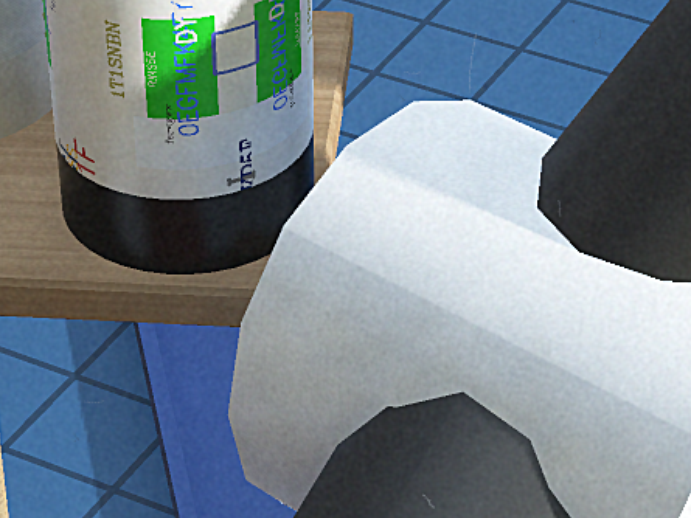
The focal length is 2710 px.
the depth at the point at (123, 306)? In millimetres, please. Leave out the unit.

440

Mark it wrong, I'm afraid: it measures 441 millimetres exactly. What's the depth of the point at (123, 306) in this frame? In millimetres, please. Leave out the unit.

441

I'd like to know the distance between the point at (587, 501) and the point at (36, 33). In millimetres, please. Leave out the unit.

152

